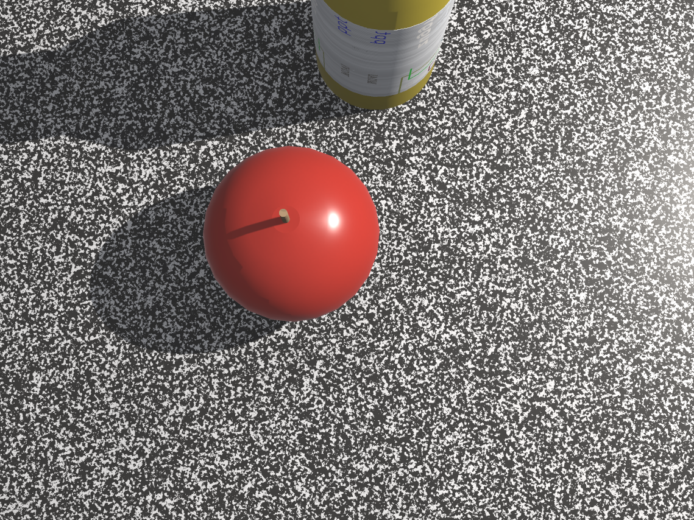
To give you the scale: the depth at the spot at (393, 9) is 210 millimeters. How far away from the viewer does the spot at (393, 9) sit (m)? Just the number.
0.21
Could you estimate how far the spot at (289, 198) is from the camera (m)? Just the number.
0.231
